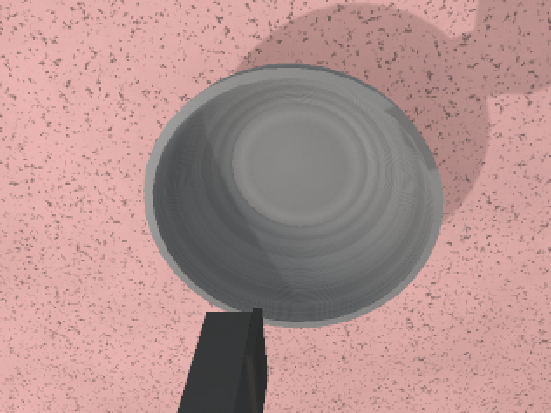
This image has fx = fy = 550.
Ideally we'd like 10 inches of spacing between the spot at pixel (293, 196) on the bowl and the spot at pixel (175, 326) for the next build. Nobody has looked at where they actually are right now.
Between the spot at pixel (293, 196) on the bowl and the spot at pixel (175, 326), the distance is 4 inches.
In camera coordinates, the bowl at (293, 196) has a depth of 9 inches.
